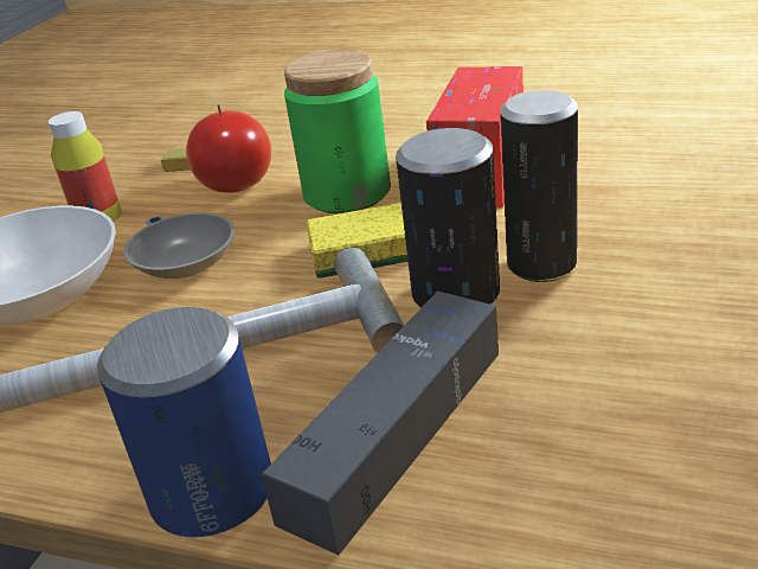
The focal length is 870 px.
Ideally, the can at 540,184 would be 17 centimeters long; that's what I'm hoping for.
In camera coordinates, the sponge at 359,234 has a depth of 70 centimeters.
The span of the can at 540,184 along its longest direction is 13.9 centimeters.
